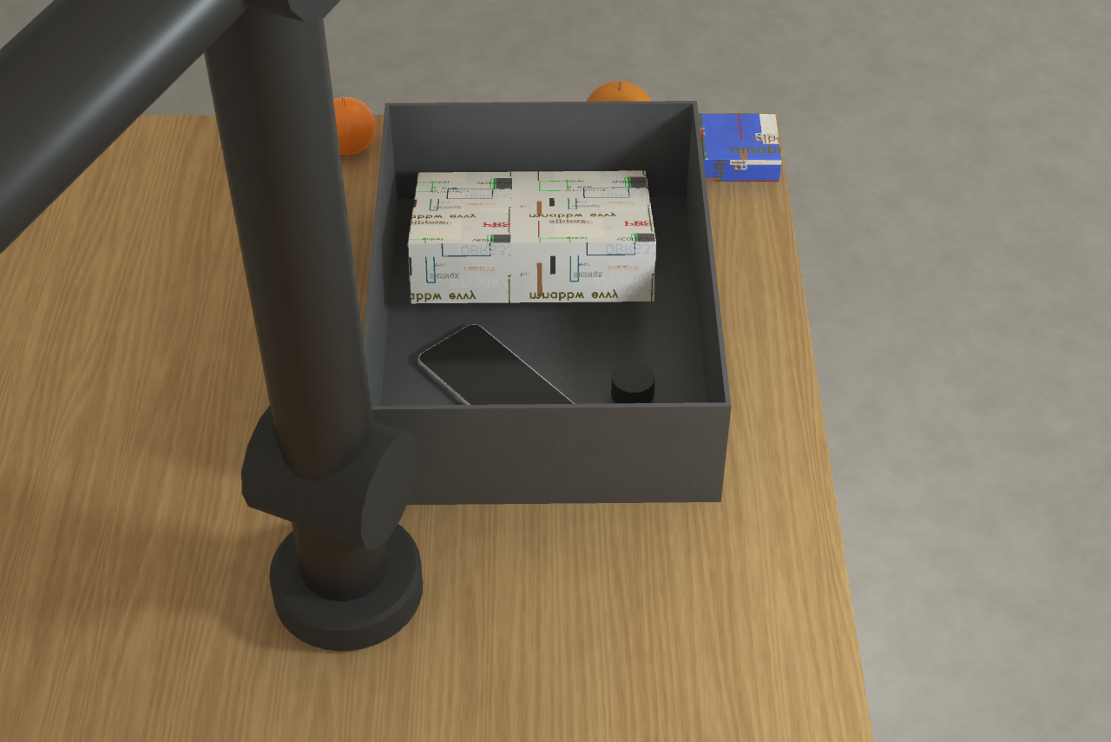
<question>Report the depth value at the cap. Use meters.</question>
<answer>roughly 1.52 meters</answer>
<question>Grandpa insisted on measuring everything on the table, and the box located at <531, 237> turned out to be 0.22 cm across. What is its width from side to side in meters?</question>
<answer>Roughly 0.22 meters. The 0.22 cm figure must have the wrong number or unit.</answer>
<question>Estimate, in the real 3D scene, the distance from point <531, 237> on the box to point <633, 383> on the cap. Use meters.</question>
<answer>roughly 0.16 meters</answer>
